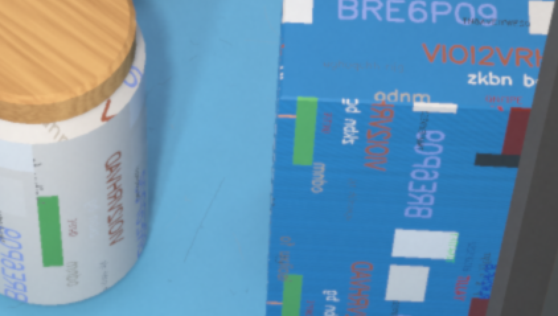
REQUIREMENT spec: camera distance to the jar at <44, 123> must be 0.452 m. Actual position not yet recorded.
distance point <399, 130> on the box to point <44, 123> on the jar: 0.115 m.
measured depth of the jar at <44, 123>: 0.734 m.
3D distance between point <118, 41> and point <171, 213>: 0.132 m.
